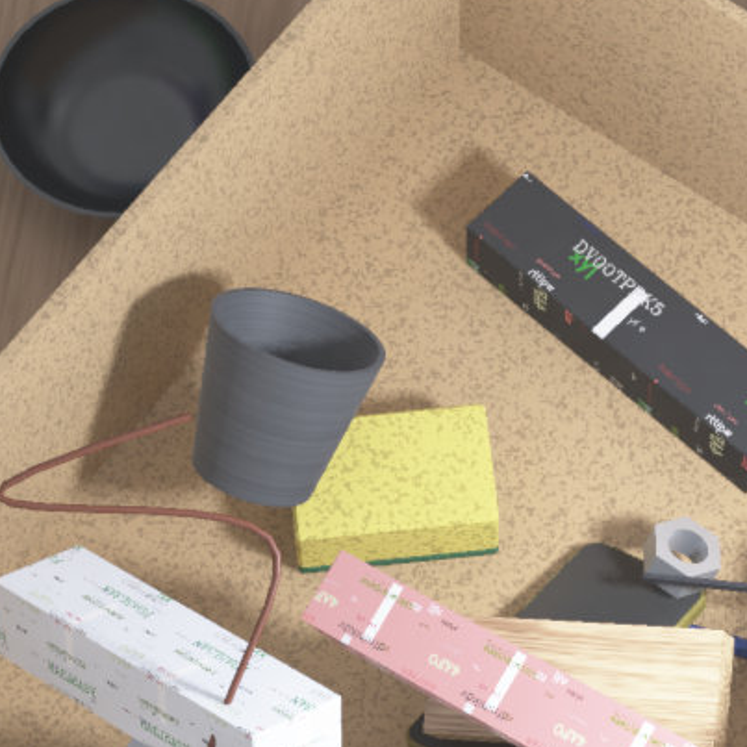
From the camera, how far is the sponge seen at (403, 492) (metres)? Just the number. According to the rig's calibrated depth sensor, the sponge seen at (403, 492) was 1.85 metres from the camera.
1.85

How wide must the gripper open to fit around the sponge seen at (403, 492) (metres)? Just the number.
0.09

